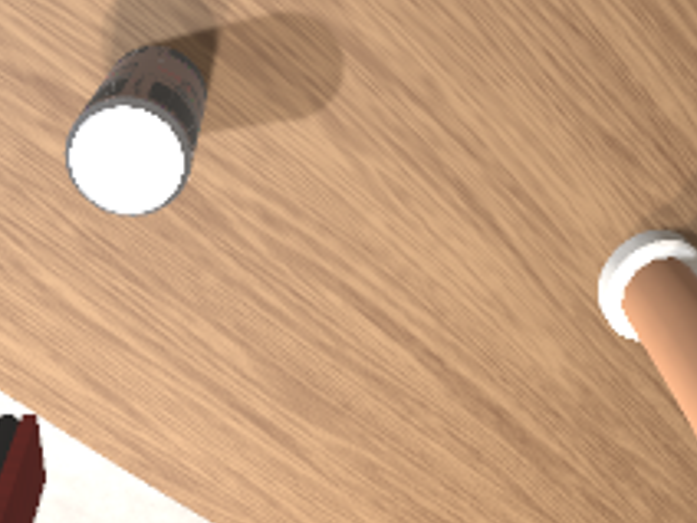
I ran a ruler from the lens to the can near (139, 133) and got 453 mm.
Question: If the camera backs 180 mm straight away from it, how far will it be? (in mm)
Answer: 633

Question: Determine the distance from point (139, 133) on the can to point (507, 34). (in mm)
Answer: 312

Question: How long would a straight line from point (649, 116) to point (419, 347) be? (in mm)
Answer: 304

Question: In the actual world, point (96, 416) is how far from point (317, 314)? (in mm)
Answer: 255

